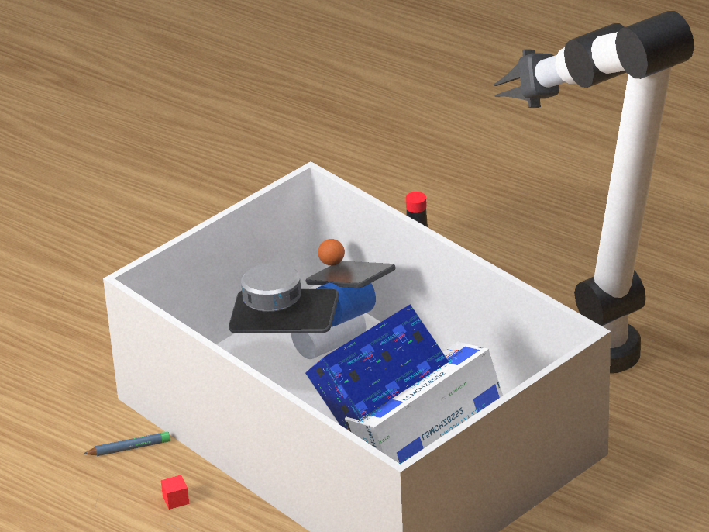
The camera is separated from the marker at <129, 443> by 3.69 metres.
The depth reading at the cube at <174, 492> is 3.58 metres.
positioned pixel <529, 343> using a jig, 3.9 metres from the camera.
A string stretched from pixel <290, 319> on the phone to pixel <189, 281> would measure 0.18 metres.
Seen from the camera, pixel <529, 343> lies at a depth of 3.9 metres.
